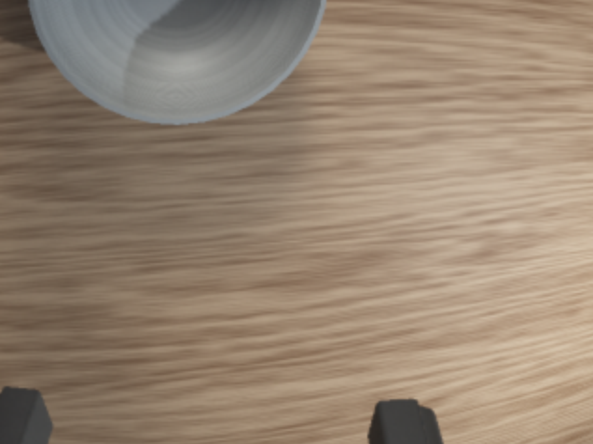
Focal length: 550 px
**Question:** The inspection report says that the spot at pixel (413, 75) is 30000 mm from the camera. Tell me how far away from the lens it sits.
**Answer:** Roughly 368 mm. The 30000 mm figure must have the wrong number or unit.

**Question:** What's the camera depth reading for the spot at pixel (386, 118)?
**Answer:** 377 mm

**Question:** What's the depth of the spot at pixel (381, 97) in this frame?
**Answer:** 370 mm

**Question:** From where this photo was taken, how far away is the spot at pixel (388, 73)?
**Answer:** 363 mm

